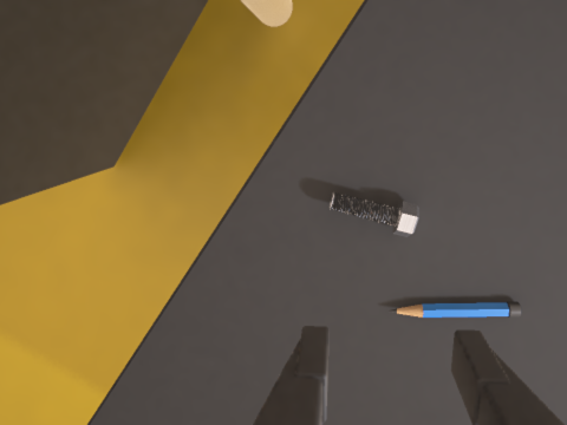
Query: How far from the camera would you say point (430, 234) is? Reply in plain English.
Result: The depth is 281 mm.
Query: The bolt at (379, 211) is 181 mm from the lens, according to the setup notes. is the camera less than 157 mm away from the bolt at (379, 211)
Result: No.
